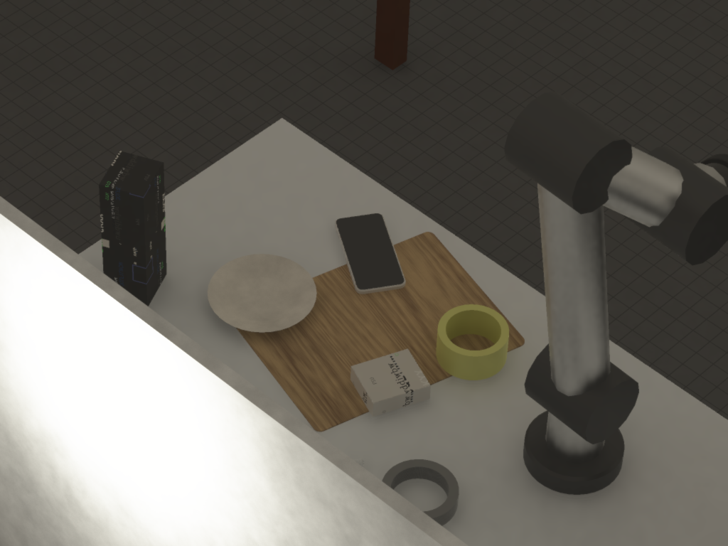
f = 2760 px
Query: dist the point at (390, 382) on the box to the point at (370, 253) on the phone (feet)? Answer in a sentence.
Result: It's about 1 foot.
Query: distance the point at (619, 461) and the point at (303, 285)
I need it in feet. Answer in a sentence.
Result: My estimate is 2 feet.
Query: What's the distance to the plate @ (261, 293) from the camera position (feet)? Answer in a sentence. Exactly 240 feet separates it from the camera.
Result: Roughly 13 feet. The 240 feet figure must have the wrong number or unit.
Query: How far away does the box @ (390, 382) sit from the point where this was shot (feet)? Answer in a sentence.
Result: The depth is 12 feet.
